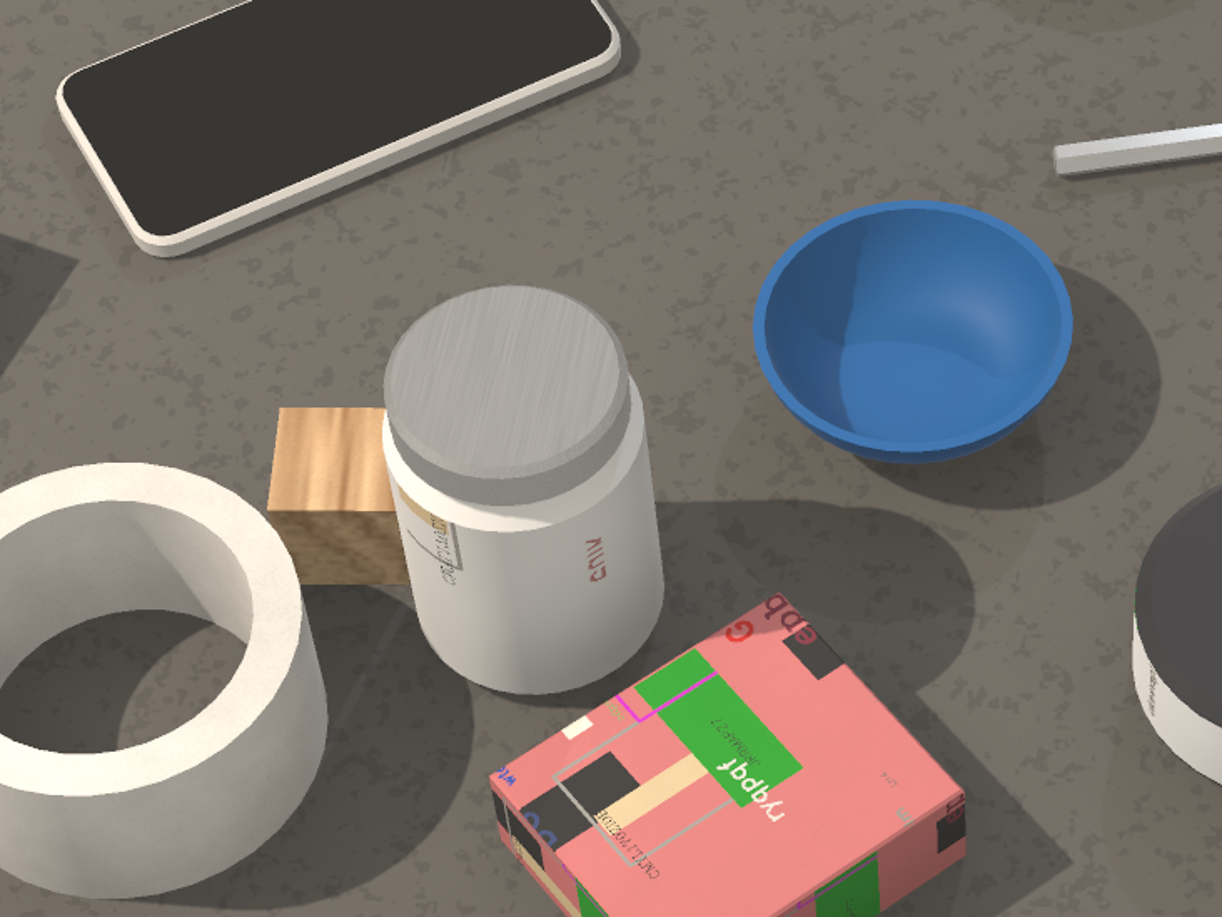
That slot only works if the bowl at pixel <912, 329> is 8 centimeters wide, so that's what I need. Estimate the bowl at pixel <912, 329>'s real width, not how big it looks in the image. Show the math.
Distance from the camera: about 115.5 cm
Opposite edges: (753, 332), (1070, 332)
Size in the image = 1070 - 753 = 317 px
Focal length: about 4370 px
Real size = distance from the camera * size in the image / focal length = 115.5 * 317 / 4370 = 8.4 cm
